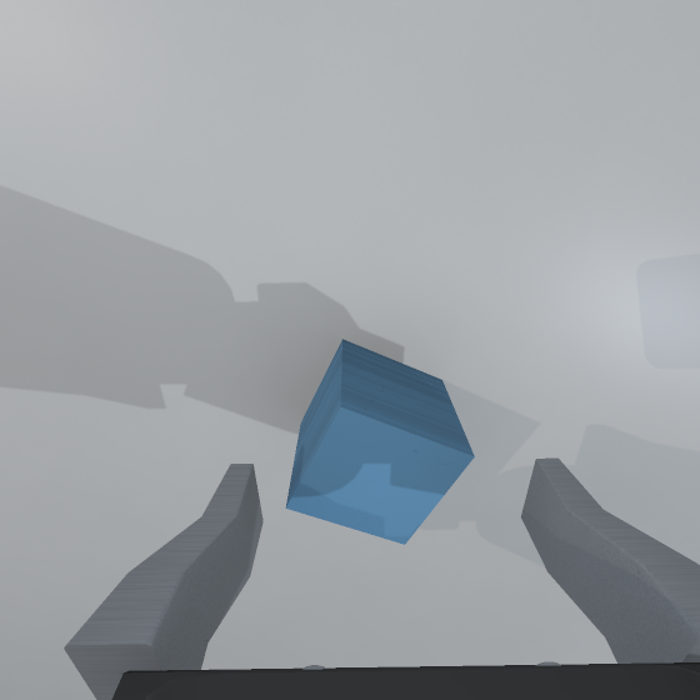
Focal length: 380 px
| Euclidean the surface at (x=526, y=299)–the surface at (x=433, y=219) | 4 centimetres |
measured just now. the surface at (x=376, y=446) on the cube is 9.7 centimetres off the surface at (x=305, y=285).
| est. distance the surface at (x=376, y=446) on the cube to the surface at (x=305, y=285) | 9.7 centimetres |
